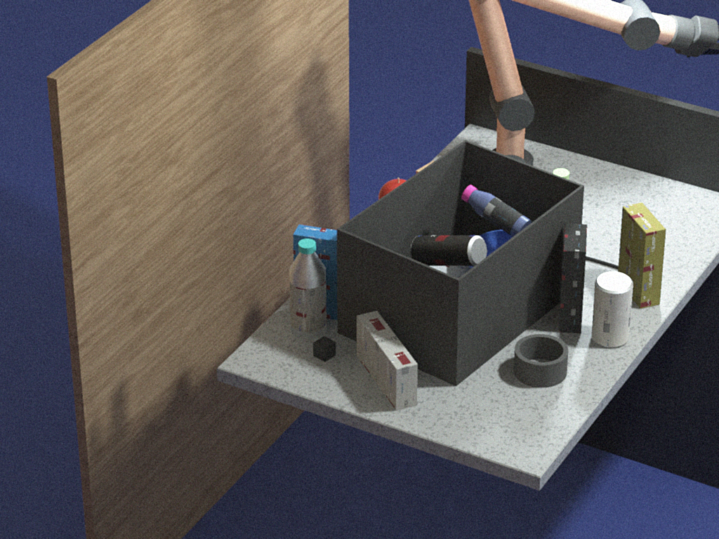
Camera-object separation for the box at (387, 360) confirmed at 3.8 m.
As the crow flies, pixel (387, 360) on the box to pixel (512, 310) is 0.26 m.
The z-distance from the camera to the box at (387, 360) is 3.8 m.
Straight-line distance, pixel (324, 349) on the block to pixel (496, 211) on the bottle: 0.38 m.
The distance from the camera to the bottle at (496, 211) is 3.99 m.
